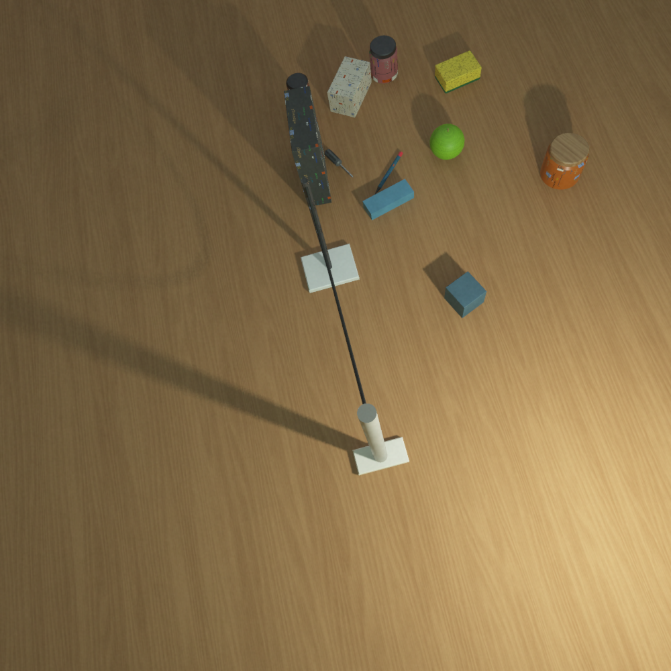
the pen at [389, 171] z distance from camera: 1.47 m
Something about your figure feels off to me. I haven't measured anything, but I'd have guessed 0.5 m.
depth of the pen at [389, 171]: 1.47 m
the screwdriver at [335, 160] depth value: 1.49 m
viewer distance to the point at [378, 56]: 1.49 m
